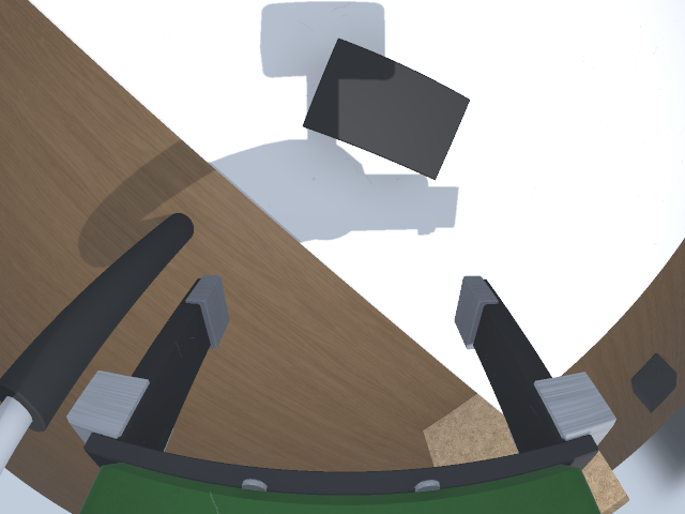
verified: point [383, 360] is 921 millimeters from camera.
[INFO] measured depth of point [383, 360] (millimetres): 921
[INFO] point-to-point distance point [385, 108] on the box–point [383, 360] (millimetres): 881
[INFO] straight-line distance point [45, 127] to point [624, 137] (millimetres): 1066
